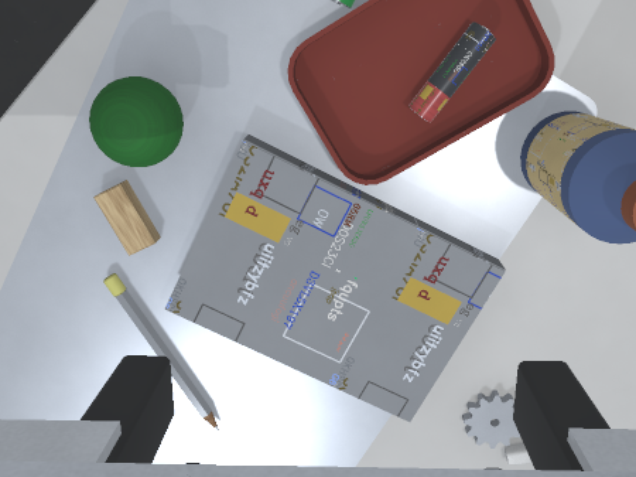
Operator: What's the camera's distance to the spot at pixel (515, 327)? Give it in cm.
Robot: 45
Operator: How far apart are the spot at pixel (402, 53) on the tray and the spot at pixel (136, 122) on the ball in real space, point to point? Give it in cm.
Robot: 17.2
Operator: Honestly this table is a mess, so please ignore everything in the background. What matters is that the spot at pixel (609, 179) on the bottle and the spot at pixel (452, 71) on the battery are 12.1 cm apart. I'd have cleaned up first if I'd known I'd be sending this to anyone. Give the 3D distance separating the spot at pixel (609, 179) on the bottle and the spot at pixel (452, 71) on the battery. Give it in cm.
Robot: 12.1
